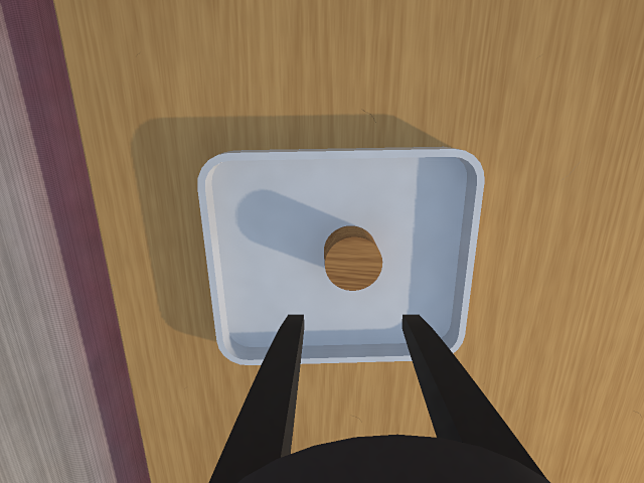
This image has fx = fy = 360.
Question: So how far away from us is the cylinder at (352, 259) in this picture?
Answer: 235 millimetres

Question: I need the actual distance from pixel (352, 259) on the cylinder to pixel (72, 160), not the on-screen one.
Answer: 239 millimetres

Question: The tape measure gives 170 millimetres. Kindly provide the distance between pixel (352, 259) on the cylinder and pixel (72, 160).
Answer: 170 millimetres

